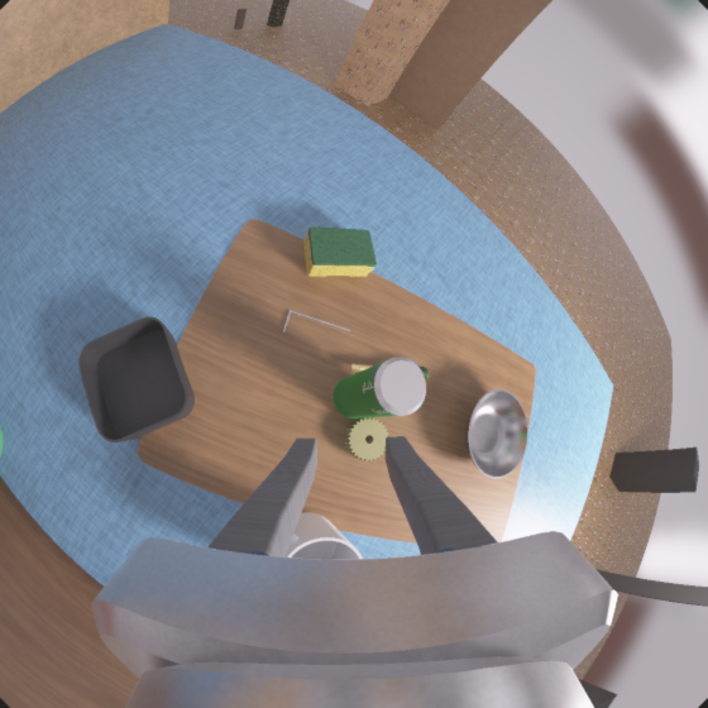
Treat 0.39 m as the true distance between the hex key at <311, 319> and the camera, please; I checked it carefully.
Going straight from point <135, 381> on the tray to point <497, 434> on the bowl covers 0.53 m.
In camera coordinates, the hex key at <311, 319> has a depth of 0.39 m.
